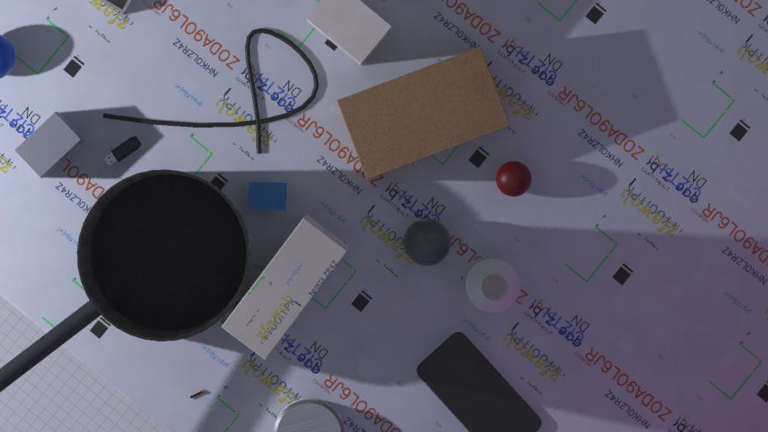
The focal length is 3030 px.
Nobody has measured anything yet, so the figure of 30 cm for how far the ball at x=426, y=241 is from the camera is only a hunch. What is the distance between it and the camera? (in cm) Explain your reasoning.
True size ≈ 5.4 cm
Edge pixels: (404, 241), (450, 241)
Size in pixels = 450 - 404 = 46 px
Depth = focal length · true size / size in pixels = 3030 · 5.4 / 46 = 355.7 cm
